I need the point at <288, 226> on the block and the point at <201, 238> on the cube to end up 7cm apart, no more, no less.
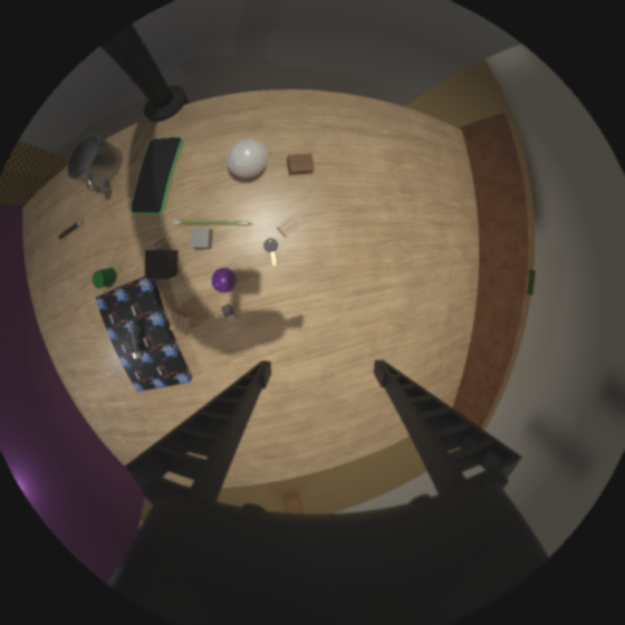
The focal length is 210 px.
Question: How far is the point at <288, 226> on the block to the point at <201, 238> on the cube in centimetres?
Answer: roughly 14cm

